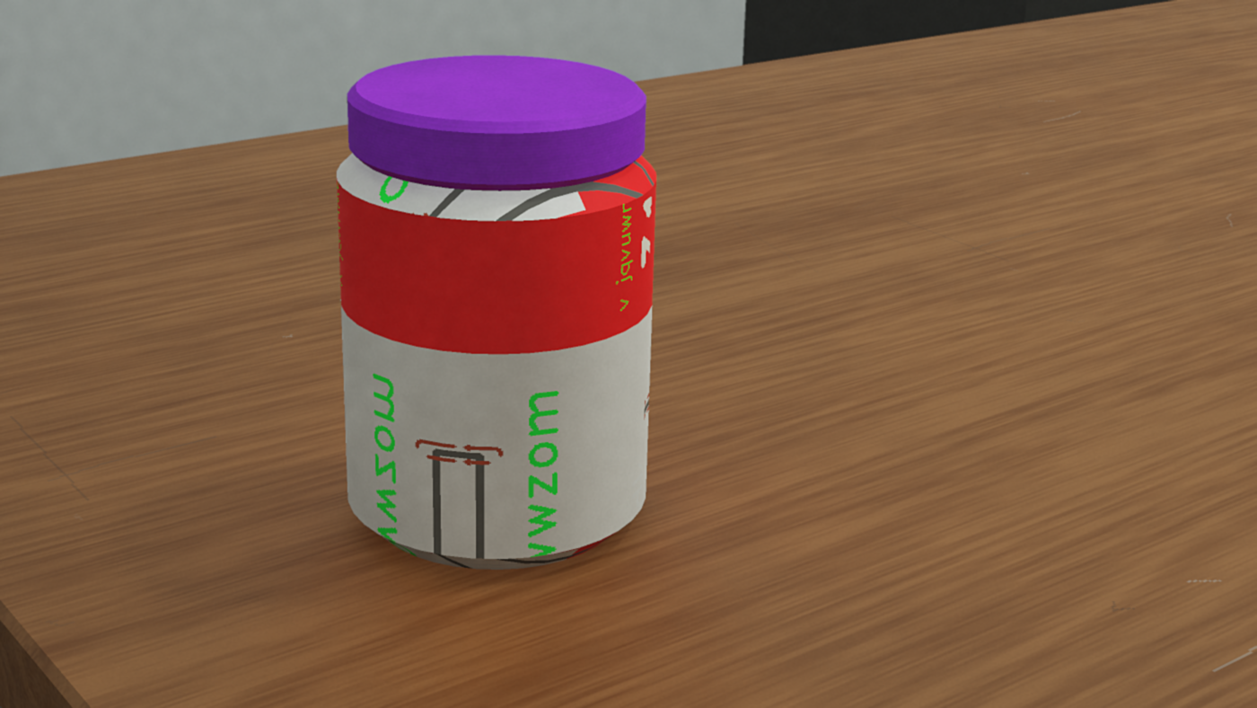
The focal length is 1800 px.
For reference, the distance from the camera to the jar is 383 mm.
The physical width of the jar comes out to 70 mm.
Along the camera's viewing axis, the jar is 383 mm out.
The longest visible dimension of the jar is 120 mm.
